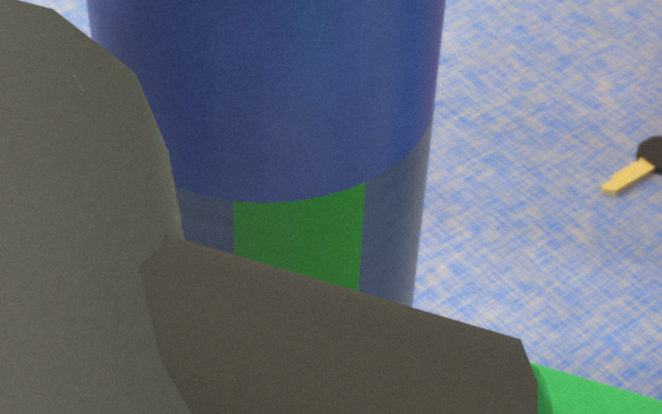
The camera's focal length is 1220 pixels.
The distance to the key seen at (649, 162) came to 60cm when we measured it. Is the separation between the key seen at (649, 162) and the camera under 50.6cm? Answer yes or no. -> No.
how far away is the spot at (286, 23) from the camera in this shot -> 27.6cm.
